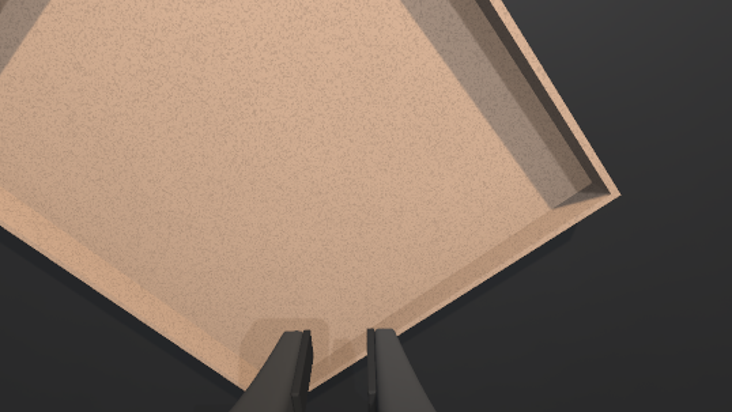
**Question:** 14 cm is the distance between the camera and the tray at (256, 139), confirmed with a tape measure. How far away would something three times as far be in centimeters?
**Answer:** 42 cm

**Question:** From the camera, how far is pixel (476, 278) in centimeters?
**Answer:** roughly 15.3 cm

